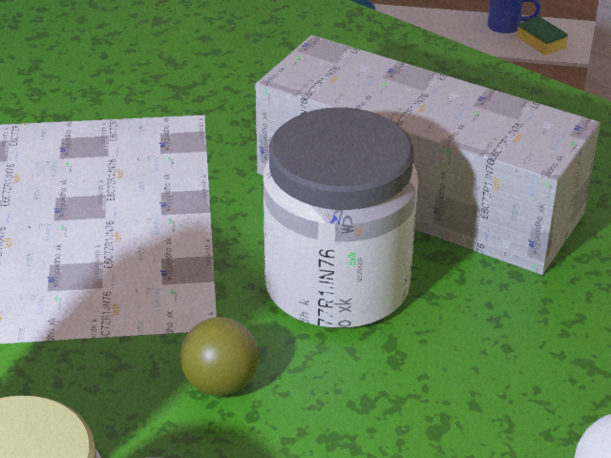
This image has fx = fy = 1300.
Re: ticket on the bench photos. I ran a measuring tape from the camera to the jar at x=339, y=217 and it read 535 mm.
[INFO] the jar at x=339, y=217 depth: 535 mm
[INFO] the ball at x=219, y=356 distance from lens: 524 mm
